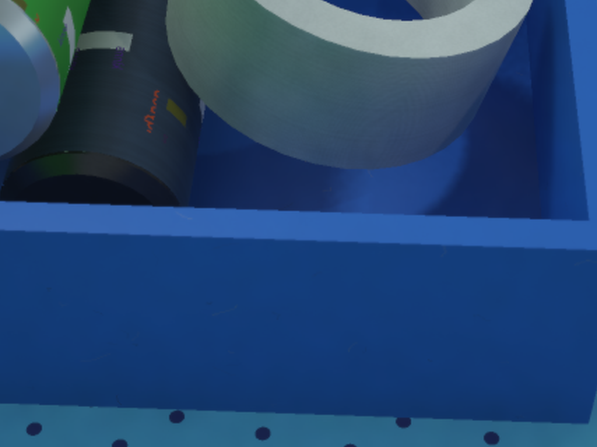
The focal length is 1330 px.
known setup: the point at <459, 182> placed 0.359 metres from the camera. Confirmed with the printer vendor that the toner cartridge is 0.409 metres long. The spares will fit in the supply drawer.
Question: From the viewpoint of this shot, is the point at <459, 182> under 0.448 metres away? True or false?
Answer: True.

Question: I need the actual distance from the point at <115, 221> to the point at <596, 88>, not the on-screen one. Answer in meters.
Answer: 0.111 metres.

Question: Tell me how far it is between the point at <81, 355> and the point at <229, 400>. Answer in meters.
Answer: 0.036 metres.

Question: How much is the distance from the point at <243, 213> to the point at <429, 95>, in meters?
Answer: 0.064 metres.

